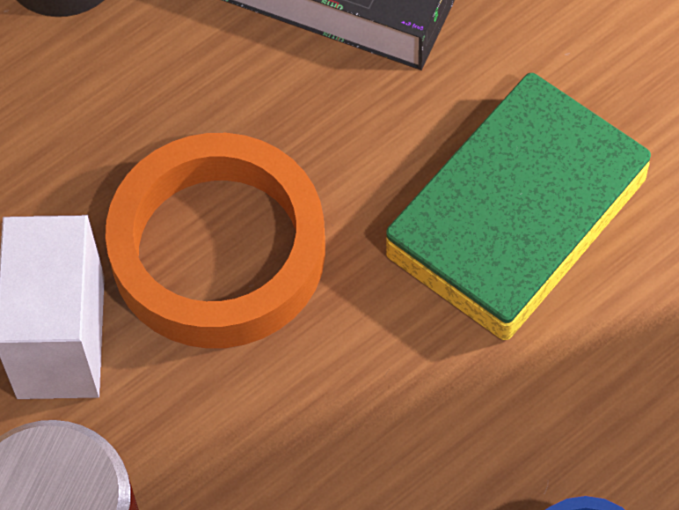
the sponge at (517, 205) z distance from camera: 99 cm
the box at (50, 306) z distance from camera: 93 cm
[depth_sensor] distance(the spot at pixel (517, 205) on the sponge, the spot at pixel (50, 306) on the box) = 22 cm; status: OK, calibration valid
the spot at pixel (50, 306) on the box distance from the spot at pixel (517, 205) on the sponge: 22 cm
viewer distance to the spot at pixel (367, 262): 99 cm
